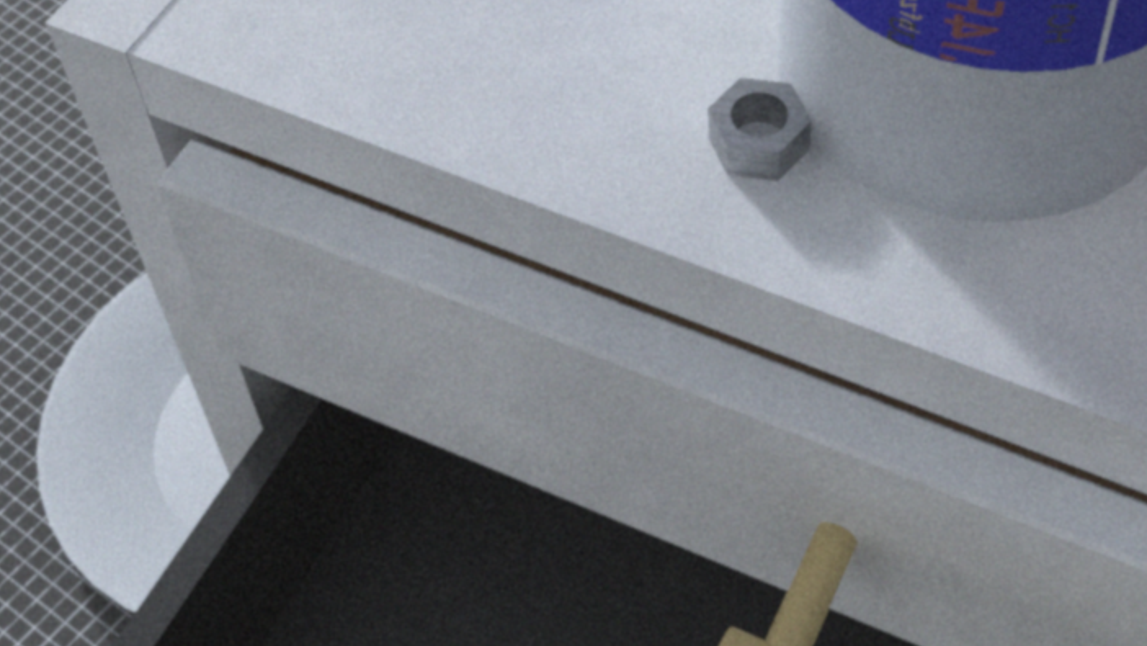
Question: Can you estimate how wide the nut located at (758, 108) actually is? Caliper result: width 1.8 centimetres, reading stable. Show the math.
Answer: True span = 1.8 cm (from the question)
Answer: 1.8 cm
